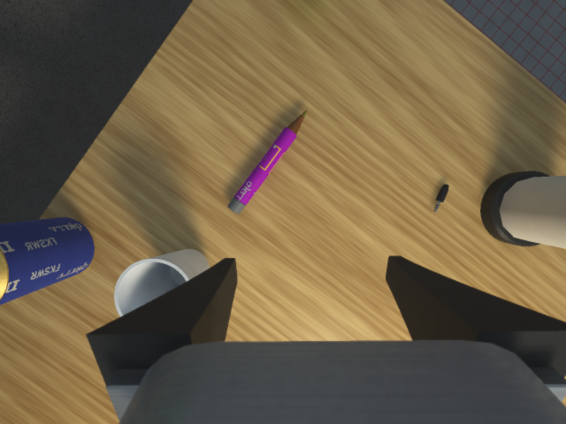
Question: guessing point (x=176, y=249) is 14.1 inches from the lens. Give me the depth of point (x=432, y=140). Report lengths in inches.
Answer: ~12.4 inches.

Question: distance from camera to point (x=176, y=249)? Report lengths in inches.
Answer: ~12.8 inches.

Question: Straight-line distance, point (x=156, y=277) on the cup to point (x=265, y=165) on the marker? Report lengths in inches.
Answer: ~7 inches.

